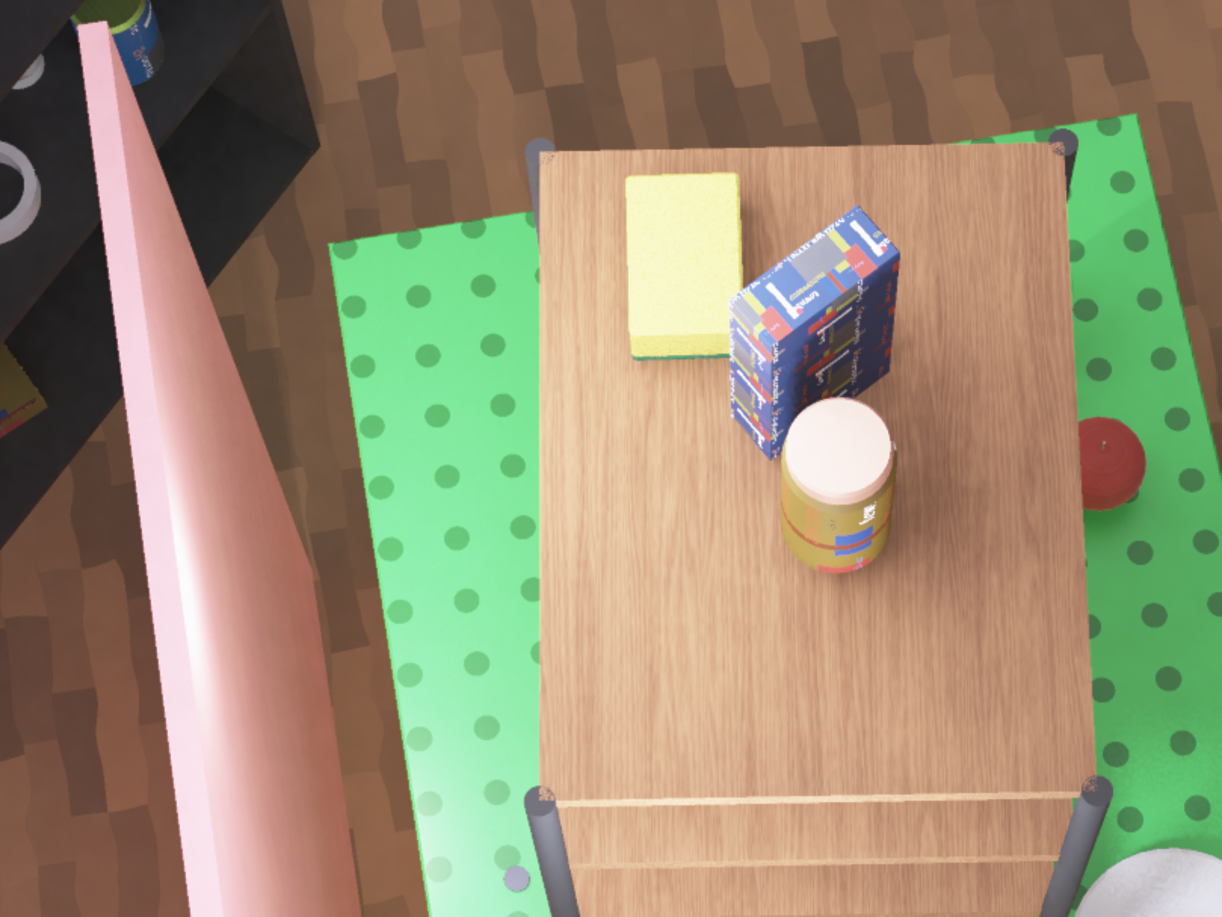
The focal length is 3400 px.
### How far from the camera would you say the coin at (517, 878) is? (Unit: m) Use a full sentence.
In camera coordinates, the coin at (517, 878) has a depth of 2.53 metres.

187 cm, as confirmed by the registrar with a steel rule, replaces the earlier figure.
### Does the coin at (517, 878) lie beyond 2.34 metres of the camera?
No.

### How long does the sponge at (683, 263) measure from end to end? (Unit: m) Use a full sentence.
The longest visible dimension of the sponge at (683, 263) is 0.08 metres.

